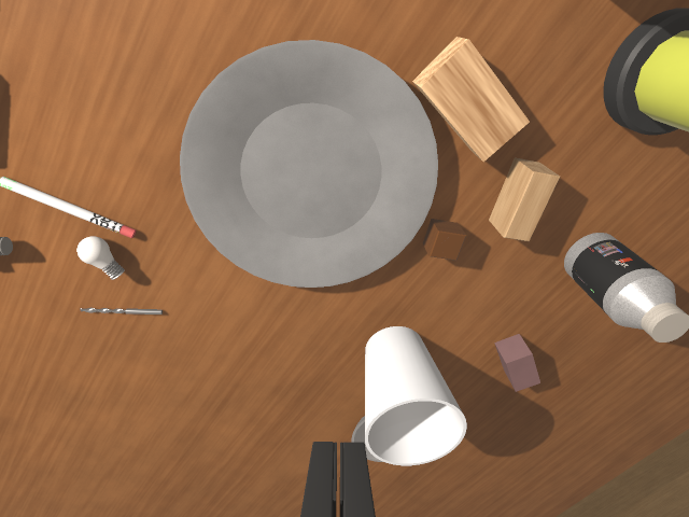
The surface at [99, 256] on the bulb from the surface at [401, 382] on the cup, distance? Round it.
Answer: 0.28 m or so.
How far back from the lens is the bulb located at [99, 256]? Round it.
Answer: Its depth is about 0.36 m.
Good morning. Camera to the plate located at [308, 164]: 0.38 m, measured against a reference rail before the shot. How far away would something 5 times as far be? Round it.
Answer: Going by the figure you gave, it's 1.9 m.
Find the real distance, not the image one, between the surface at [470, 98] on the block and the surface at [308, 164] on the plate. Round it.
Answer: It comes to 0.15 m.
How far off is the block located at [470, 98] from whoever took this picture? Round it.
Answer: It's 0.34 m away.
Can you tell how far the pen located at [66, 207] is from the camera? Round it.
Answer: 0.38 m from the camera.
